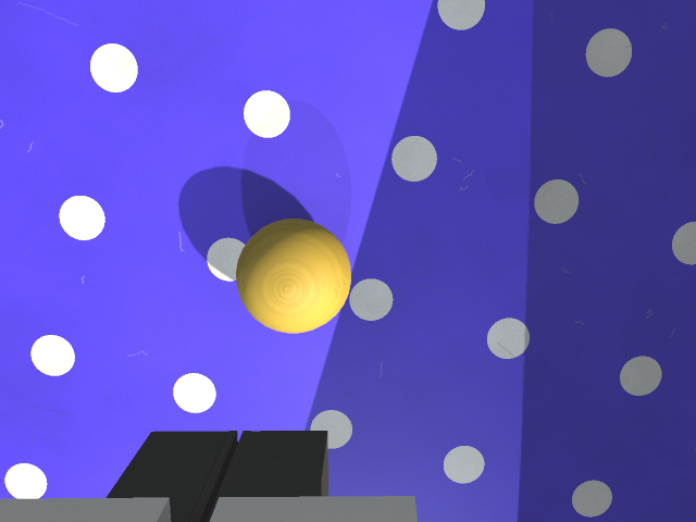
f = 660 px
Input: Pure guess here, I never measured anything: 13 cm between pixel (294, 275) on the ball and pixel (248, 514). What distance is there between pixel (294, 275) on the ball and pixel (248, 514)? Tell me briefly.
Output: Around 14.5 cm.
